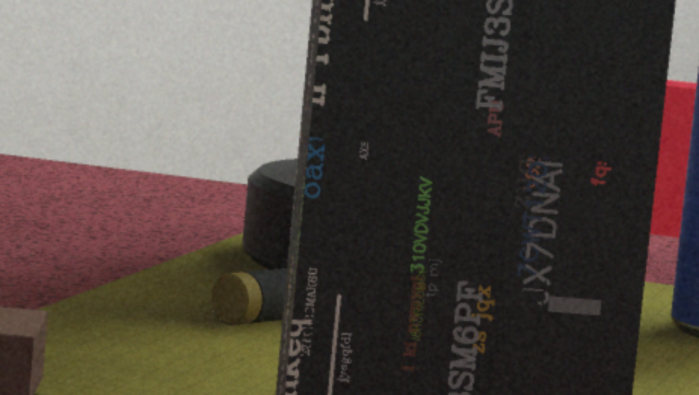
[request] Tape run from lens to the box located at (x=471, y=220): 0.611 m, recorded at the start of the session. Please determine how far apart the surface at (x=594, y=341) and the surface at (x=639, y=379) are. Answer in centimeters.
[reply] Straight line: 21.4 cm.
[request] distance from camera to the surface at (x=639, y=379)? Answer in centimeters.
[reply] 82.8 cm from the camera.
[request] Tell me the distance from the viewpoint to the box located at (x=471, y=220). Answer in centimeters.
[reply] It's 61.1 cm, as stated.
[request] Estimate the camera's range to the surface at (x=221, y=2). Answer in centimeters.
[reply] It's 401.3 cm away.
